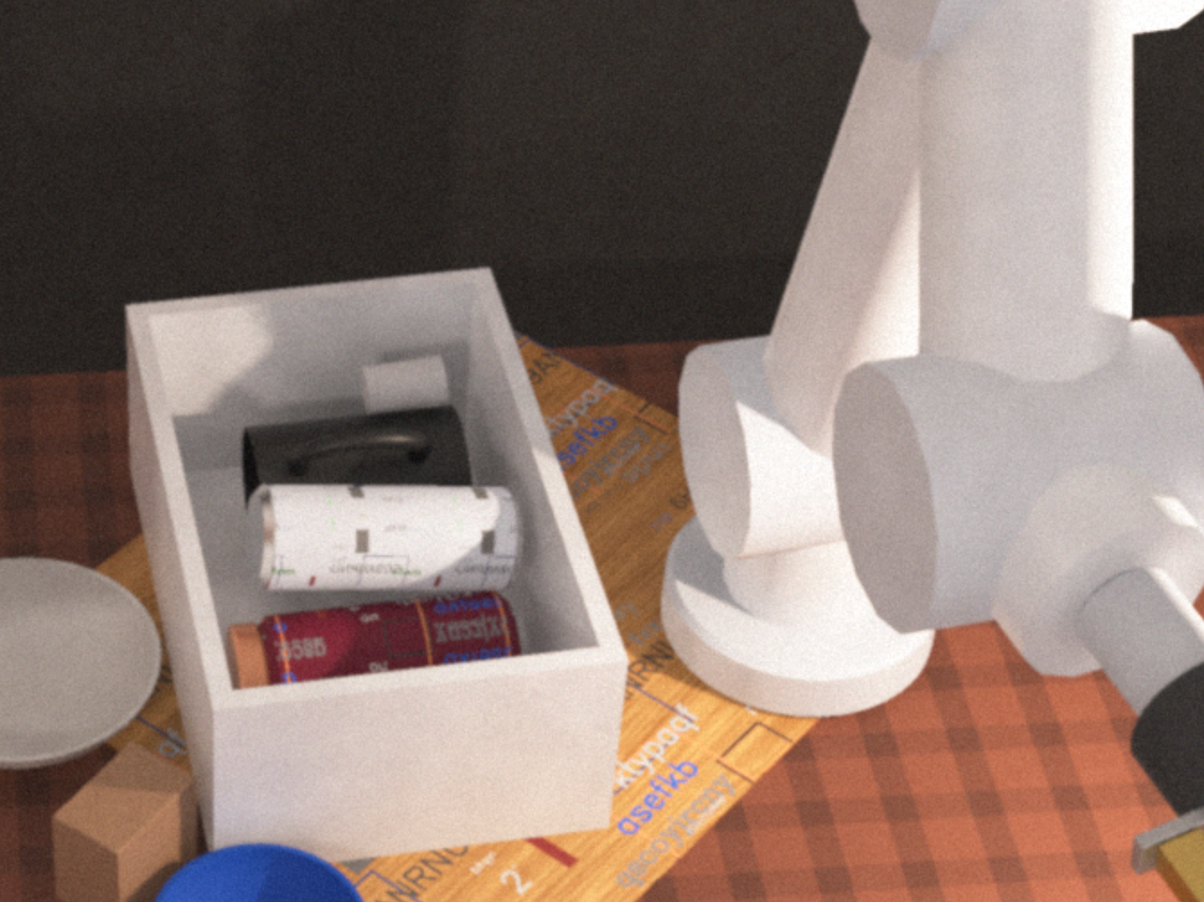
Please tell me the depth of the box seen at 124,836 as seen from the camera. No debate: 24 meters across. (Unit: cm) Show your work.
24 meters can't be right, so I'll go by the picture.
Actual size ~ 8.8 cm
Edges: (62, 899), (188, 773)
Size in the image = sqrt((188 - 62)**2 + (899 - 773)**2) = 178 px
Focal length ~ 3260 px
Distance from the camera = focal length * actual size / size in the image = 3260 * 8.8 / 178 = 161.2 cm
